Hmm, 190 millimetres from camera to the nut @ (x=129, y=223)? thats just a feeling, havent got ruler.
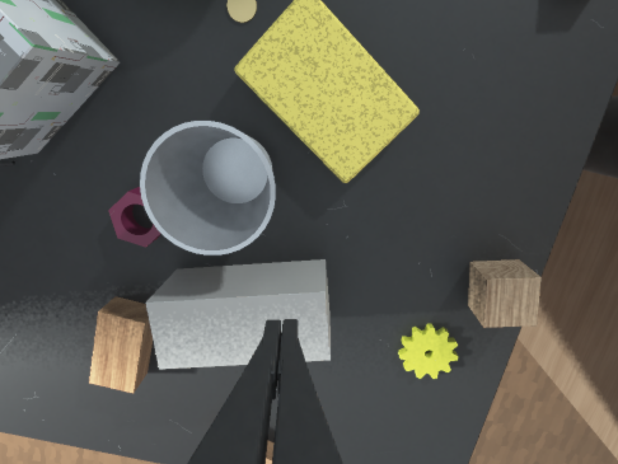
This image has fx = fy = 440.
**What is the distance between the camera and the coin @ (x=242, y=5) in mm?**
About 305 millimetres.

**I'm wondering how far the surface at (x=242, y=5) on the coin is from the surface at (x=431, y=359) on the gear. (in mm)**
About 310 millimetres.

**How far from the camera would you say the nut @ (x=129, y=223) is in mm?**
About 343 millimetres.

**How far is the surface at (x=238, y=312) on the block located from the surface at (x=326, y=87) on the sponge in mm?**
About 163 millimetres.

